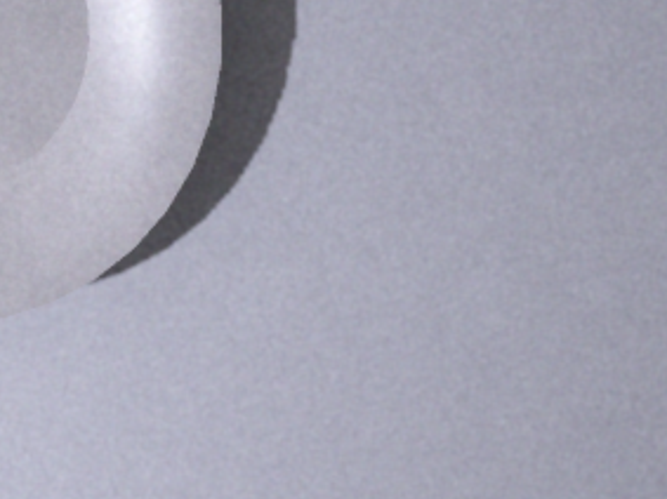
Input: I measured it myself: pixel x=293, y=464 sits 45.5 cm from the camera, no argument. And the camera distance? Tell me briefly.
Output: 45.5 cm, as you mentioned.
